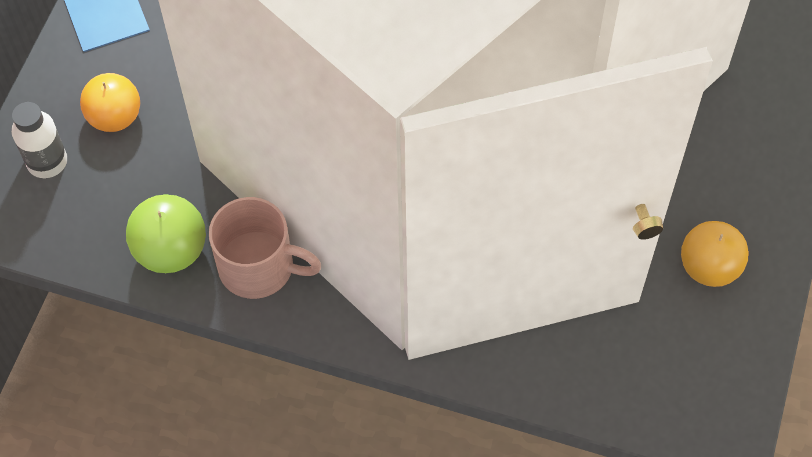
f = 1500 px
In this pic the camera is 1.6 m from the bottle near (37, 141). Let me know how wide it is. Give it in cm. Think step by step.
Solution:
Depth = 160.0 cm (given)
Opposite edges: (18, 148), (57, 131)
Size in the image = sqrt((57 - 18)^2 + (148 - 131)^2) = 43 px
True size = depth * size in the image / focal length = 160.0 * 43 / 1500 = 4.6 cm
